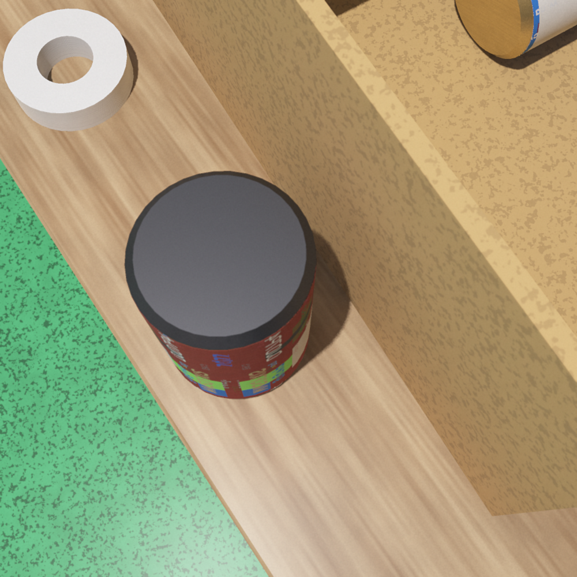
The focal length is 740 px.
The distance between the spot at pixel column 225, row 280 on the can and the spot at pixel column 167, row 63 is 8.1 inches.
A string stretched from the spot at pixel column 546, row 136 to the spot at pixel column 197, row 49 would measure 7.7 inches.
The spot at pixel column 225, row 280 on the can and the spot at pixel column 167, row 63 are 8.1 inches apart.
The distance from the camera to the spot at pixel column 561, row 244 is 15.1 inches.
